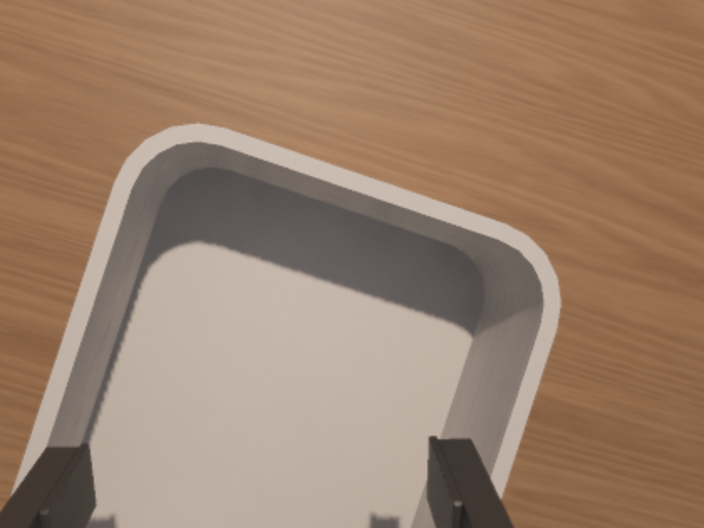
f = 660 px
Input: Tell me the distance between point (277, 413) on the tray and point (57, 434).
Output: About 6.3 cm.
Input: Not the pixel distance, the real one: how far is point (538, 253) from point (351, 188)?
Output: About 4.7 cm.
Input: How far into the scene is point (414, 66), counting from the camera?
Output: About 20 cm.
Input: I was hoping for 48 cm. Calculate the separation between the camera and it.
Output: About 20 cm.
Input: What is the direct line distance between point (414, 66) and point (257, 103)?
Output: About 4.8 cm.
